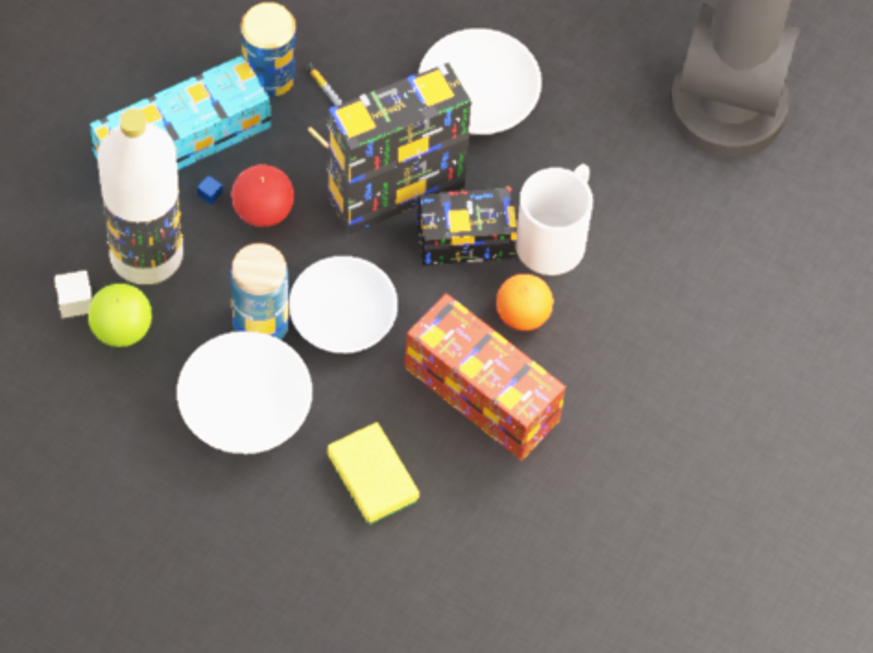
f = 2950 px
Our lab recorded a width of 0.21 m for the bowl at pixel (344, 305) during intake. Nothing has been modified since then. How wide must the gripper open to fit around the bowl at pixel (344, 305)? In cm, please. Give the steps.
Real size = 21.0 cm (your figure)
So the width is 21.0 cm.
